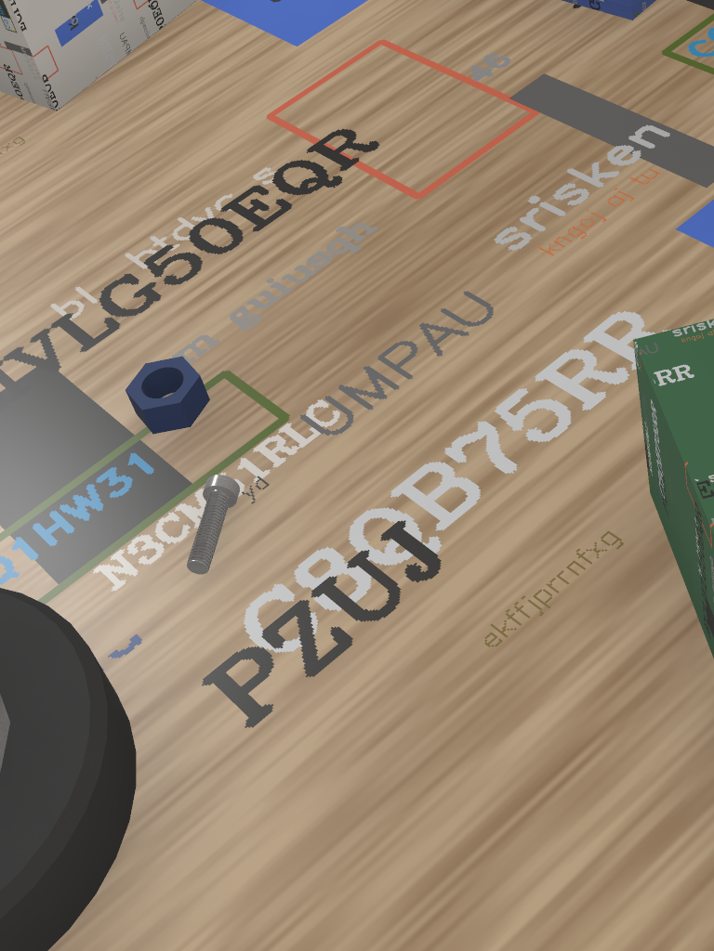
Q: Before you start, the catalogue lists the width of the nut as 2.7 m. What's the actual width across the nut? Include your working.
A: 2.7 m can't be right, so I'll go by the picture.
Depth: about 56.5 cm
Opposite edges: (135, 409), (201, 379)
Size in pixels = sqrt((201 - 135)^2 + (409 - 379)^2) = 72 px
Focal length: about 1500 px
True size = depth * size in pixels / focal length = 56.5 * 72 / 1500 = 2.7 cm
